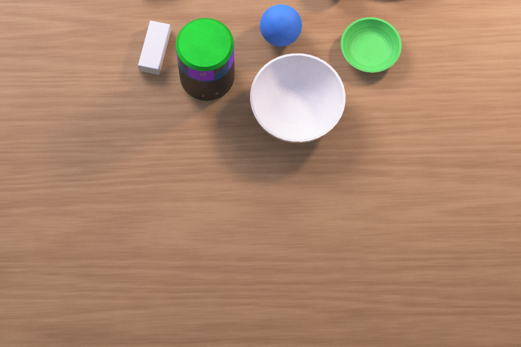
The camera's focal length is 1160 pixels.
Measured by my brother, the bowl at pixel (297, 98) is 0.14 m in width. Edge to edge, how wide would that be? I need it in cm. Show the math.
Physical span ≈ 14.0 cm (given)
No estimate is needed, so the answer is 14.0 cm.
